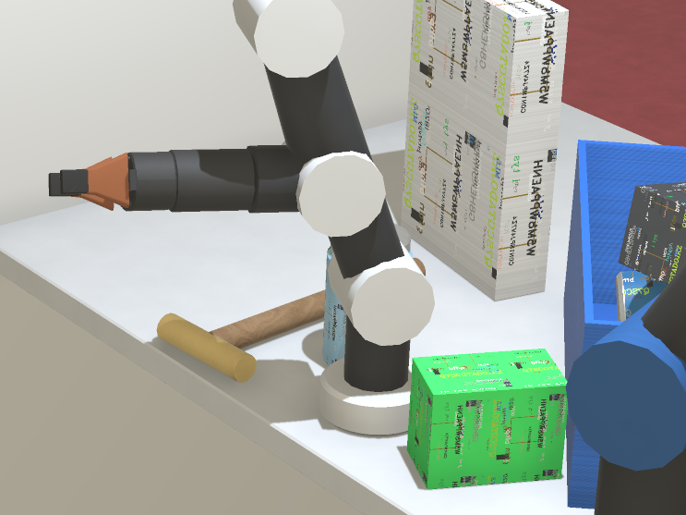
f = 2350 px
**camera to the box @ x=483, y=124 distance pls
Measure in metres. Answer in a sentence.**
Seen from the camera, the box @ x=483, y=124 lies at a depth of 2.26m.

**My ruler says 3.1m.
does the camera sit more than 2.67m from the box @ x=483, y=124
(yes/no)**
yes

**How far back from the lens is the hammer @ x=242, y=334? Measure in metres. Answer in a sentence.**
Along the camera's viewing axis, the hammer @ x=242, y=334 is 2.97m out.

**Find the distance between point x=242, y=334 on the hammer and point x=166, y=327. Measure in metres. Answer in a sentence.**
Point x=242, y=334 on the hammer and point x=166, y=327 are 0.1m apart.

